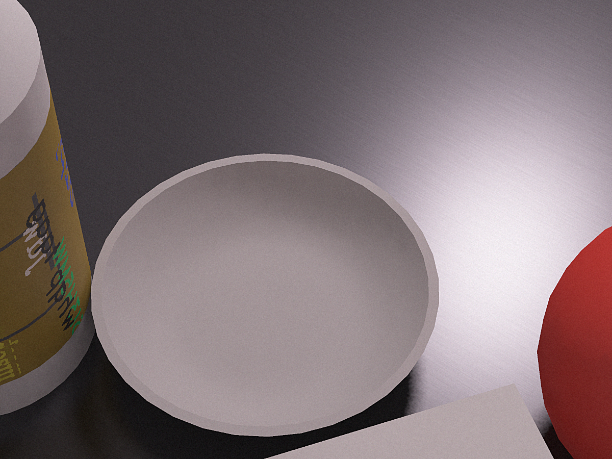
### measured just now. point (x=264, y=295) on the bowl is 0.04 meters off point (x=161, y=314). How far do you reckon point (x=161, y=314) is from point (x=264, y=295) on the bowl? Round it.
From what you told me, 0.04 meters.

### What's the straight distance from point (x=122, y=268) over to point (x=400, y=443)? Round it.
0.21 meters

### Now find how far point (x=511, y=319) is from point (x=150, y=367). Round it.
I get 0.14 meters.

